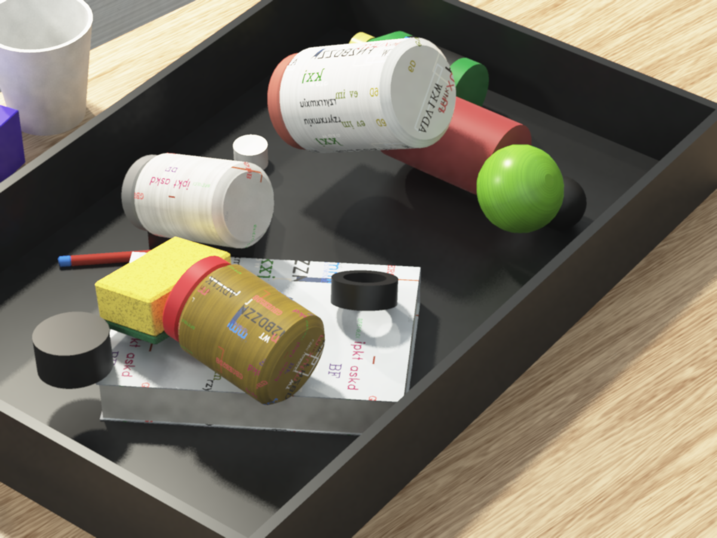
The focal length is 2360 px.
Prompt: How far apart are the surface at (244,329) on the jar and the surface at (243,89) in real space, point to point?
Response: 0.44 m

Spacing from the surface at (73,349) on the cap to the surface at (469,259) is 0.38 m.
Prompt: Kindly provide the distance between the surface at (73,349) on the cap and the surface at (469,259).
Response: 0.38 m

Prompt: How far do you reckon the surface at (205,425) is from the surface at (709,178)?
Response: 0.52 m

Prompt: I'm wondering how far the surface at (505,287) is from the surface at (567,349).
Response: 0.09 m

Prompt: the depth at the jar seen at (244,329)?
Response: 1.79 m

